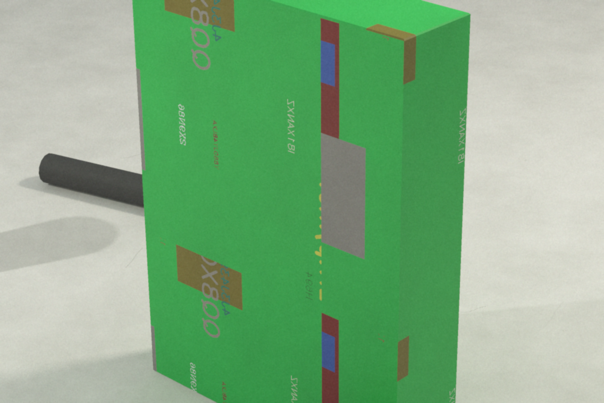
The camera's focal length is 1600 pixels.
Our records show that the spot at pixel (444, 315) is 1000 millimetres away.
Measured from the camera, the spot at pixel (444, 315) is 1000 millimetres away.
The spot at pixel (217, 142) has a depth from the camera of 1024 millimetres.
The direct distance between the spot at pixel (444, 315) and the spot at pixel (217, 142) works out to 182 millimetres.
